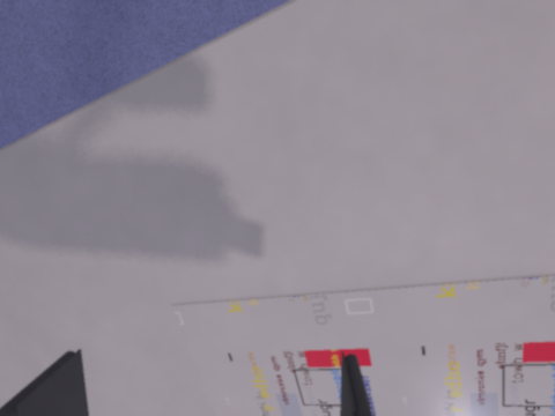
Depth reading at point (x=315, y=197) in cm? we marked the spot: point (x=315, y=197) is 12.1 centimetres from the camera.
12.1 centimetres
